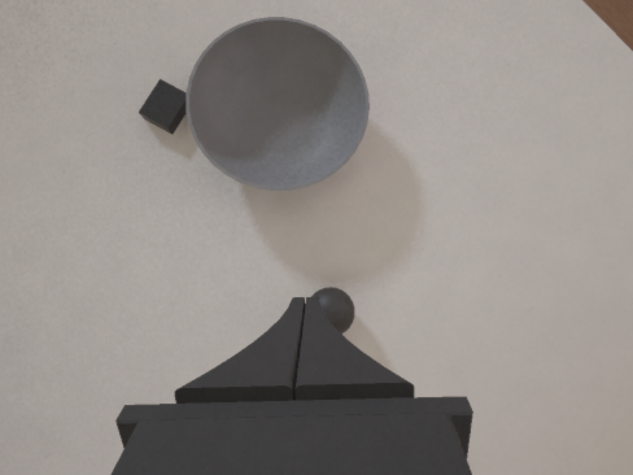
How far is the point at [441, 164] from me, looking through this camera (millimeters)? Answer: 408 millimeters
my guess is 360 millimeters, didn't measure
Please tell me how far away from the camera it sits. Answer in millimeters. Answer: 408 millimeters
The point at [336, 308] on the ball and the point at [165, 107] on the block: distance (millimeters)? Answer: 240 millimeters
